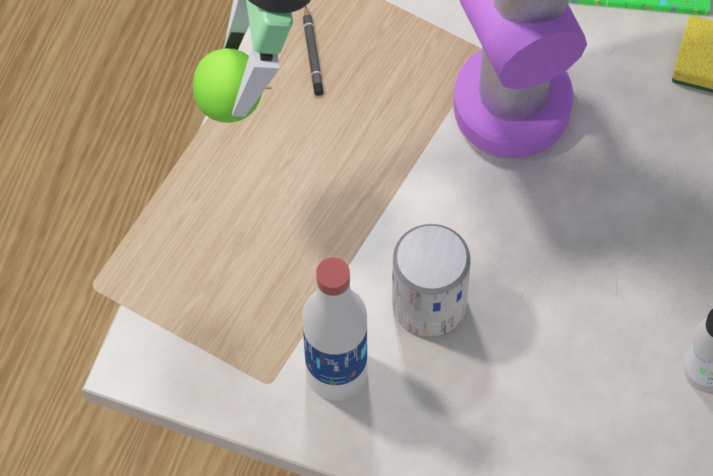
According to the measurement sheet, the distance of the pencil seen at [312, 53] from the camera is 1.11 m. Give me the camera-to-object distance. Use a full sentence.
The depth of the pencil seen at [312, 53] is 1.11 m.
